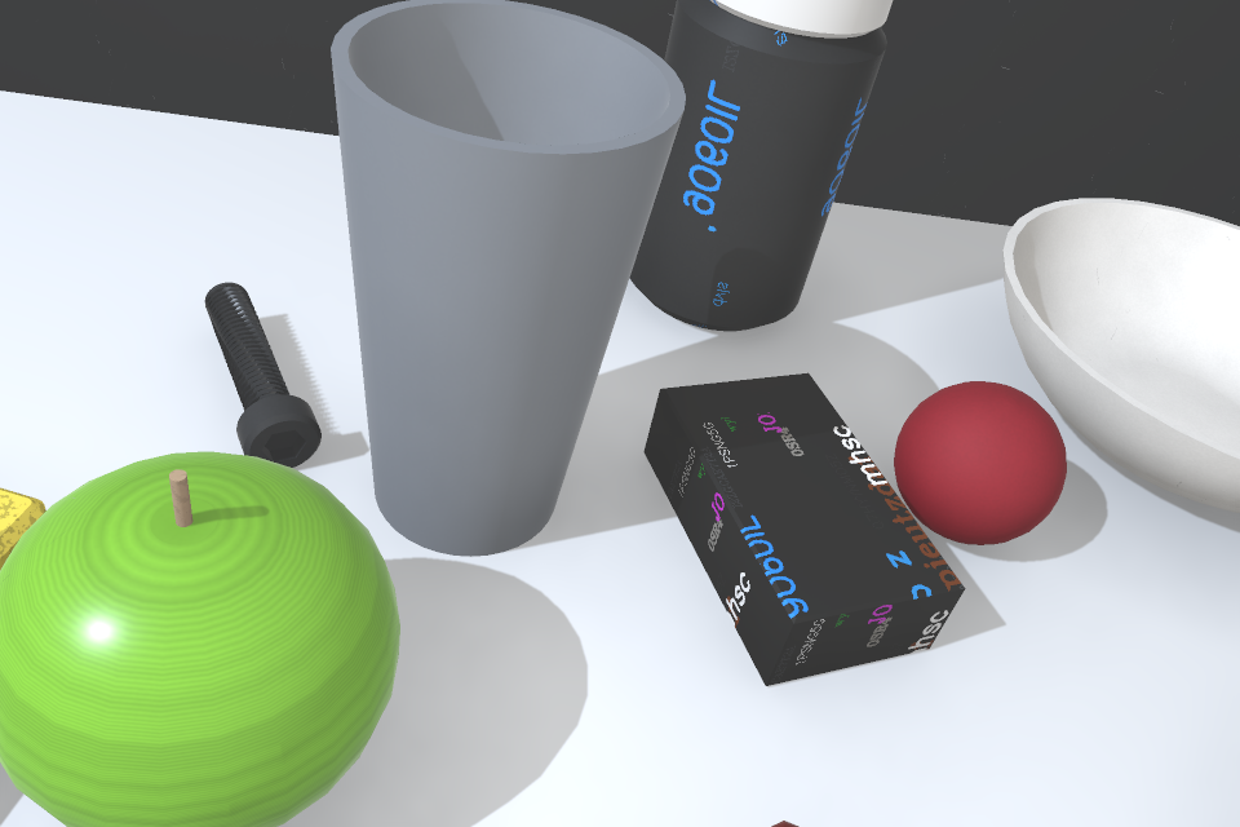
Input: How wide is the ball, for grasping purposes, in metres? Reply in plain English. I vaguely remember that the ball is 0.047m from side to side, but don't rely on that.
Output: It measures about 0.041m.
